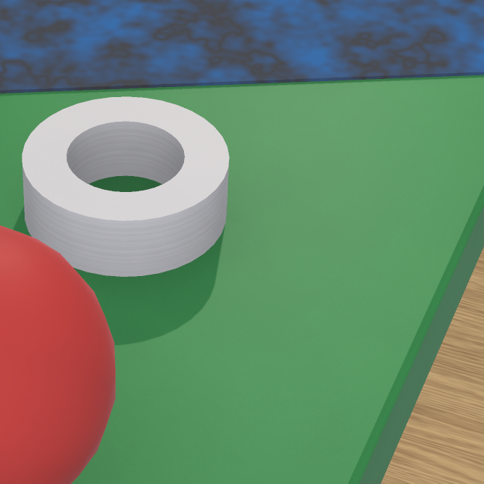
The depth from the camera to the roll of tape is 17.2 in.
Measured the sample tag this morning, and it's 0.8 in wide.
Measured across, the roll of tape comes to 2.1 in.
